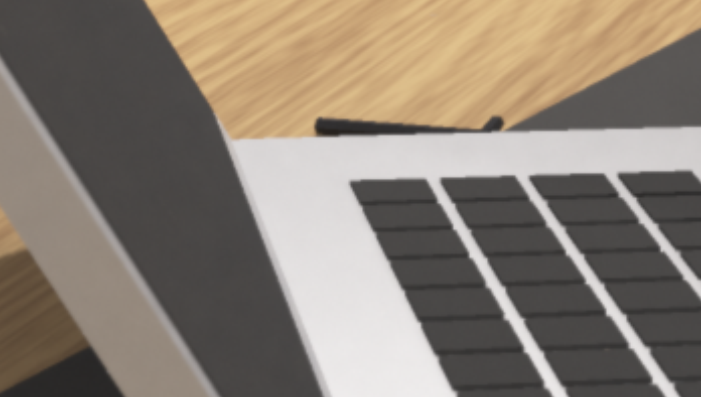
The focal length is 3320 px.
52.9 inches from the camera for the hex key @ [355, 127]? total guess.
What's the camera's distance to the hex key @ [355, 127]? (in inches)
30.5 inches.
